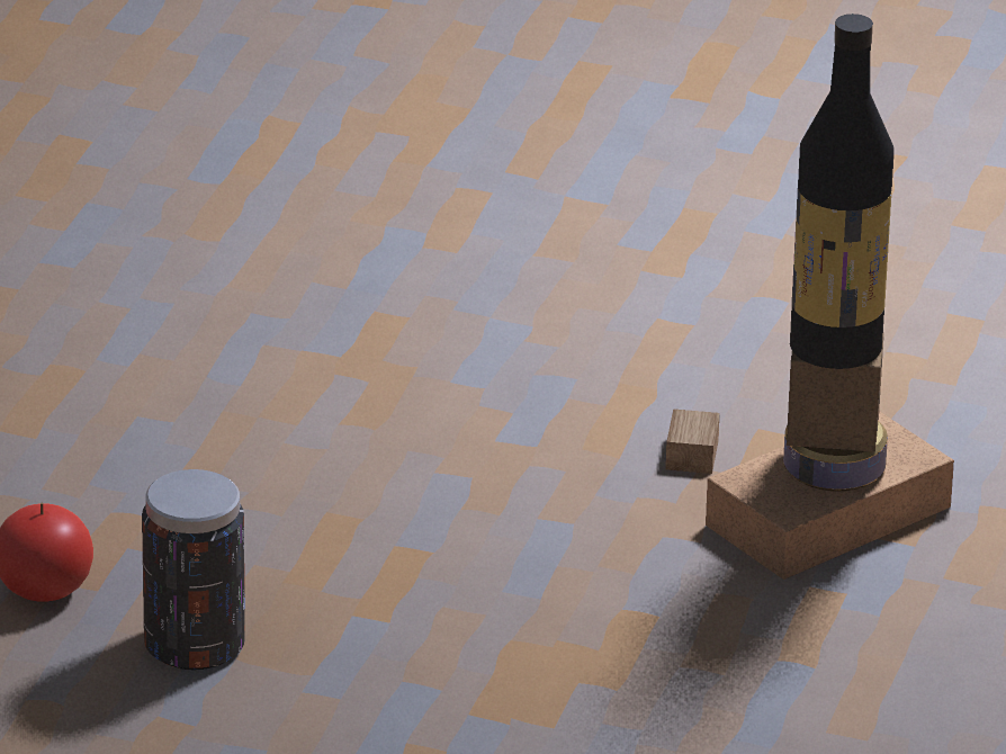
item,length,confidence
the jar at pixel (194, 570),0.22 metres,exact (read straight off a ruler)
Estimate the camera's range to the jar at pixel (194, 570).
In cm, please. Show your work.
Physical size = 22.0 cm (your figure)
Opposite edges: (192, 469), (194, 668)
Size in the image = √((194 - 192)² + (668 - 469)²) = 199 px
Focal length ≈ 6000 px
Depth = focal length · physical size / size in the image = 6000 · 22.0 / 199 = 663.3 cm
